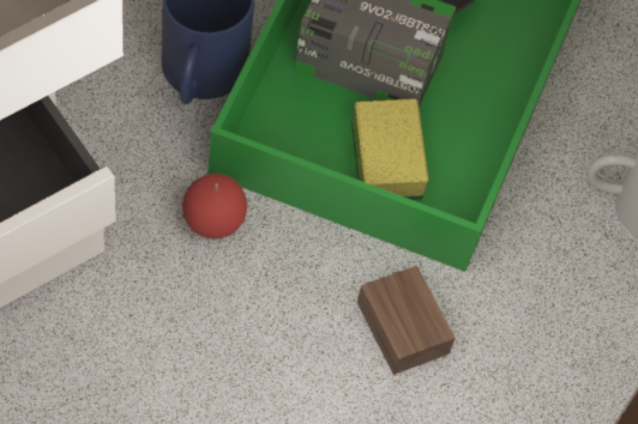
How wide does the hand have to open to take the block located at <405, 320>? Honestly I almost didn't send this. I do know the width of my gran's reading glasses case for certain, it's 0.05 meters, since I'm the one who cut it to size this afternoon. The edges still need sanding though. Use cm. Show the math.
Distance from the camera ≈ 151.1 cm
Endpoints: (373, 335), (436, 304)
Apparent size = √((436 - 373)² + (335 - 304)²) = 70 px
Focal length ≈ 1680 px
Physical size = distance from the camera · apparent size / focal length = 151.1 · 70 / 1680 = 6.3 cm
